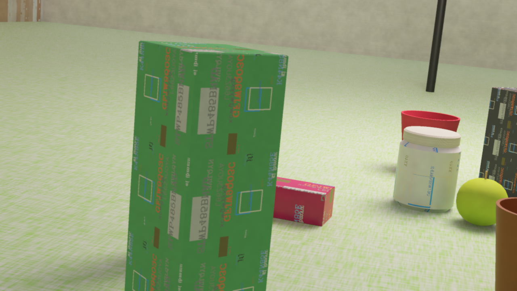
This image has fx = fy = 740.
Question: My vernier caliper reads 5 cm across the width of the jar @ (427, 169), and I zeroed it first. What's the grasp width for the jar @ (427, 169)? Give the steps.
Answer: Physical span = 5.0 cm, as given
So the width is 5.0 cm.
